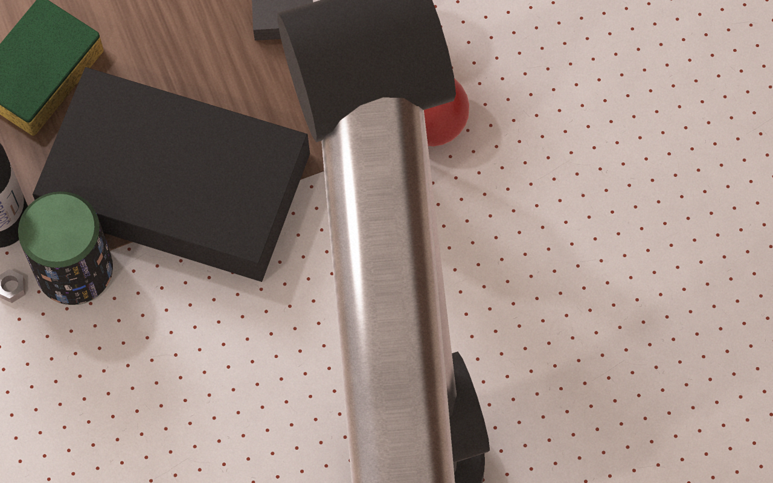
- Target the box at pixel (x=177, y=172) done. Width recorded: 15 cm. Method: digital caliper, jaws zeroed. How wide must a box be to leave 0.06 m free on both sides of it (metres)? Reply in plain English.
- Going by the figure you gave, it's 0.27 m.
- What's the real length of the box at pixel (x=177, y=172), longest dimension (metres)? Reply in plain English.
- The longest visible dimension of the box at pixel (x=177, y=172) is 0.24 m.
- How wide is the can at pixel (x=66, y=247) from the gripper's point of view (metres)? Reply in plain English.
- In reality, the can at pixel (x=66, y=247) is 0.07 m wide.
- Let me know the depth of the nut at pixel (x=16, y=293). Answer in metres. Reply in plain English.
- The distance from the camera to the nut at pixel (x=16, y=293) is 2.35 m.
